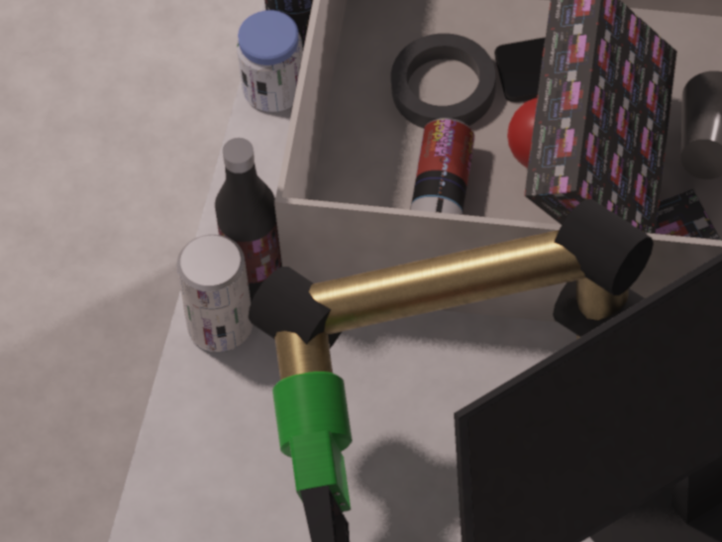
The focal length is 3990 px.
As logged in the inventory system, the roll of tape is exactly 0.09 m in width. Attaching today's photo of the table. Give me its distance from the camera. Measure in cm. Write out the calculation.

True span = 9.0 cm (your figure)
Edge pixels: (392, 83), (494, 76)
Span in pixels = √((494 - 392)² + (83 - 76)²) = 102 px
Distance = focal length × true span / span in pixels = 3990 × 9.0 / 102 = 352.1 cm
